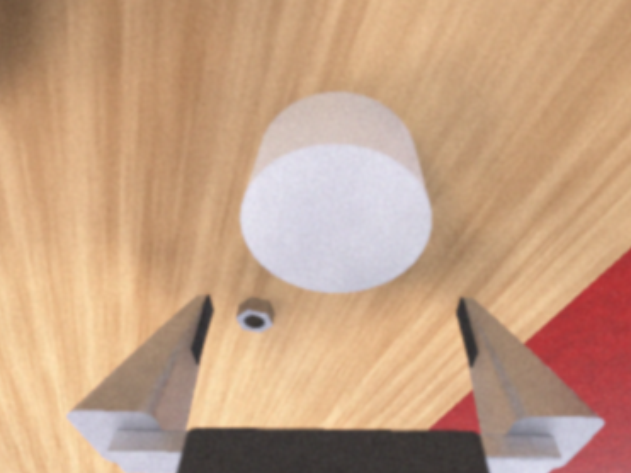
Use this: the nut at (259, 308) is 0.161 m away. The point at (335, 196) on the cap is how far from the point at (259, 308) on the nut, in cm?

about 7.9 centimeters

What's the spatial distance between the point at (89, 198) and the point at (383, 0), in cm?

about 10.6 centimeters

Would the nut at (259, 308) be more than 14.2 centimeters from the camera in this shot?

yes

